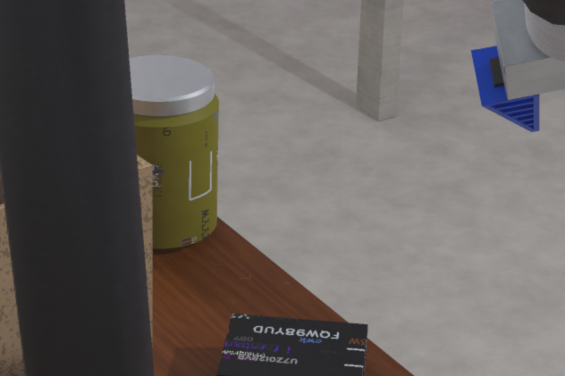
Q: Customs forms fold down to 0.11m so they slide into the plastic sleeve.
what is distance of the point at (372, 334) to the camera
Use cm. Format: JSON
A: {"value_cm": 260.9}
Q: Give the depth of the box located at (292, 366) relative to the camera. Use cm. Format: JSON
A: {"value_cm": 121.2}
